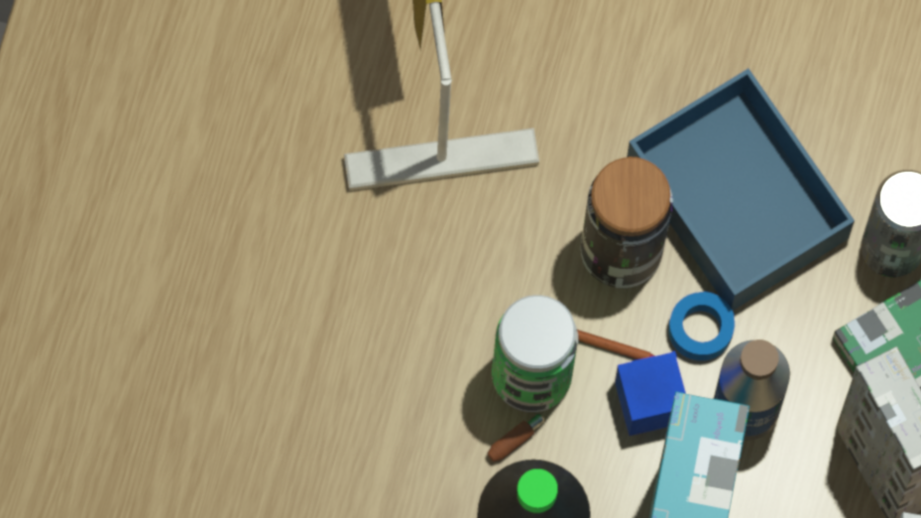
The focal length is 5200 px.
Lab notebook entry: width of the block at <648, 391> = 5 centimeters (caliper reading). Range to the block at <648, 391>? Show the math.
Physical size = 5.0 cm (given)
Endpoints: (620, 401), (684, 386)
Apparent size = √((684 − 620)² + (401 − 386)²) = 66 px
Depth = focal length × physical size / apparent size = 5200 × 5.0 / 66 = 393.9 cm
